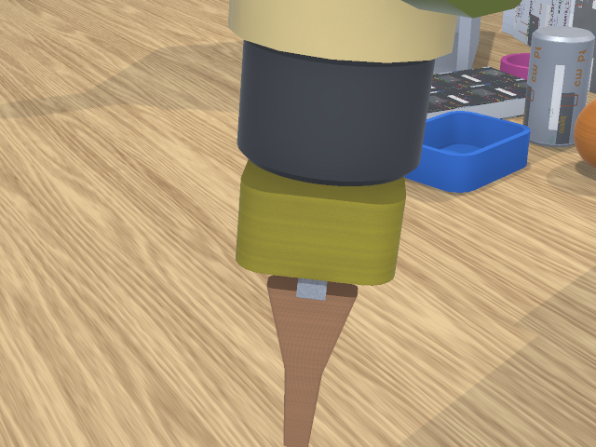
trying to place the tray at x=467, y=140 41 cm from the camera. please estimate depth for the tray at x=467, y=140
101.2 cm
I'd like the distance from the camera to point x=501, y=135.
97.9 cm
